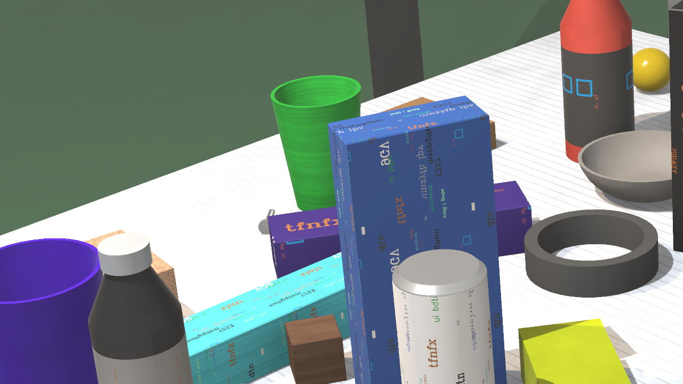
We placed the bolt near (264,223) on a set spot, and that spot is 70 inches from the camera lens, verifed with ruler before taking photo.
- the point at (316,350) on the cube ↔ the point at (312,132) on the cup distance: 14.2 inches
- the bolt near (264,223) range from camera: 70 inches
